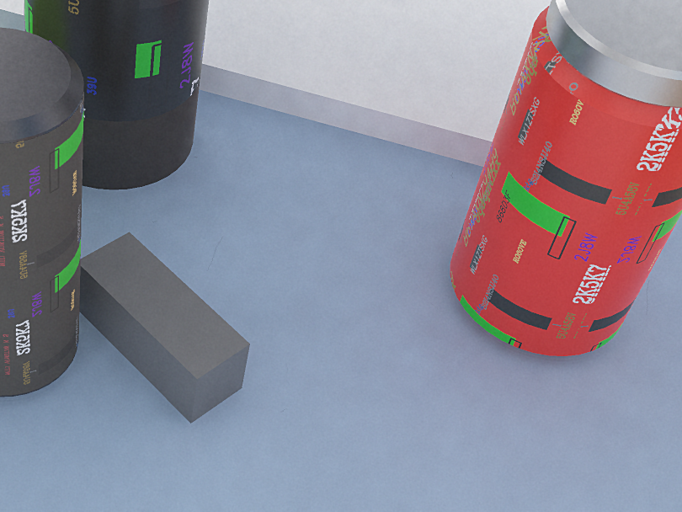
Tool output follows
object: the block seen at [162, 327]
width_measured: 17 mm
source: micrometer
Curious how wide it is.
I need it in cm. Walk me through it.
Actual span: about 1.7 cm (from the question)
There's nothing to calculate: the width is 1.7 cm.
